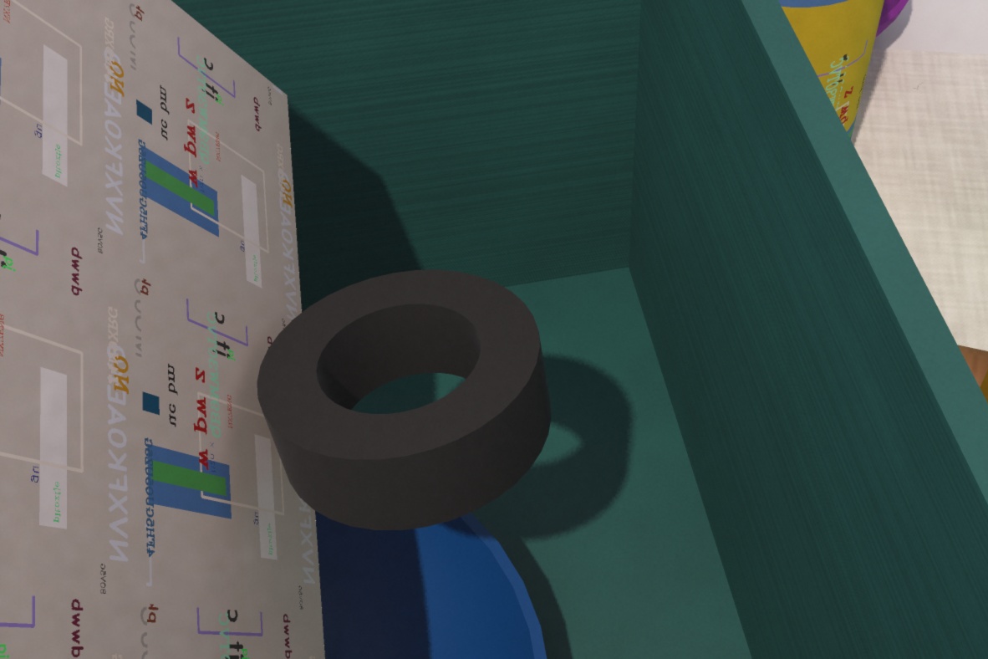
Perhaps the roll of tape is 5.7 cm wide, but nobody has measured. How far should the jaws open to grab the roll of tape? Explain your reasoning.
Depth ≈ 21.7 cm
Opposite edges: (275, 444), (541, 355)
Span in pixels = sqrt((541 - 275)^2 + (444 - 355)^2) = 280 px
Focal length ≈ 1160 px
True span = depth * span in pixels / focal length = 21.7 * 280 / 1160 = 5.2 cm
